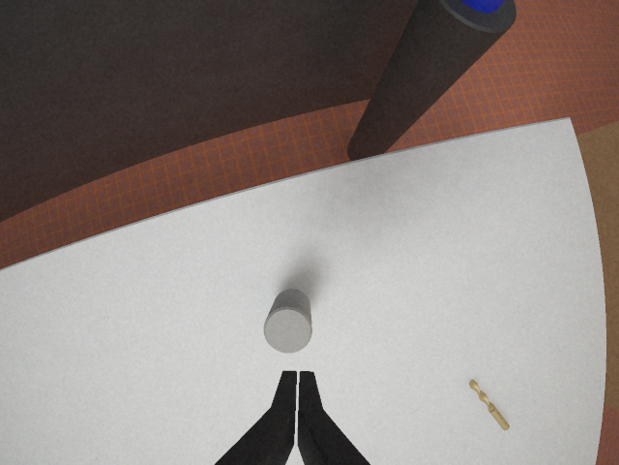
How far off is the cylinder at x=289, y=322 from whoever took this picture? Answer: 7.6 inches
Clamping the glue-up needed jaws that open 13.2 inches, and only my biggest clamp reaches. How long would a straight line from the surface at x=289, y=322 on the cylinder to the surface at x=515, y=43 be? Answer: 48.9 inches
